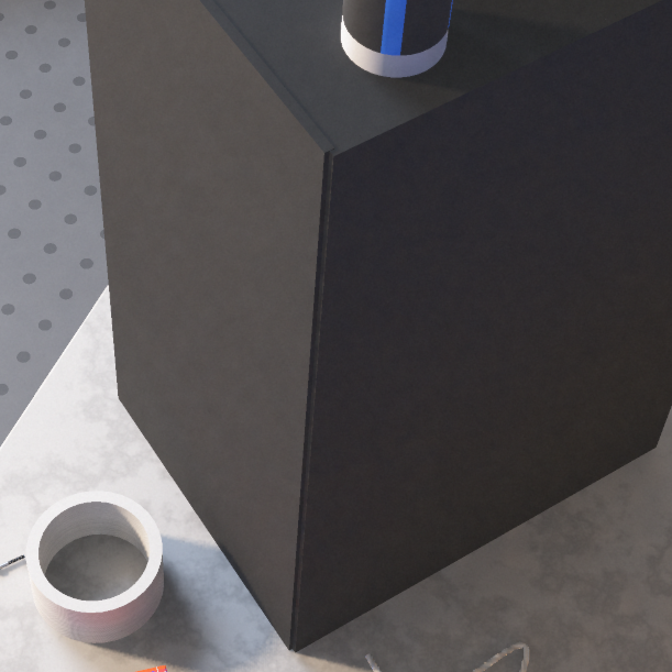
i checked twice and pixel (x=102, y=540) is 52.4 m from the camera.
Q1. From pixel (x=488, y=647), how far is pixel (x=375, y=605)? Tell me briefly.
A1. Approximately 3.3 in.

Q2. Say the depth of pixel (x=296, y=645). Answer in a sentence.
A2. It's roughly 50.5 in from the lens.

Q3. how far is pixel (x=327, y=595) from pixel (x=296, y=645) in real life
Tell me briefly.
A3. ~2.2 in

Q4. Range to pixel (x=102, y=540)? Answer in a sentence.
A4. About 52.4 in, going by the photo. Is 52.4 m a typo?

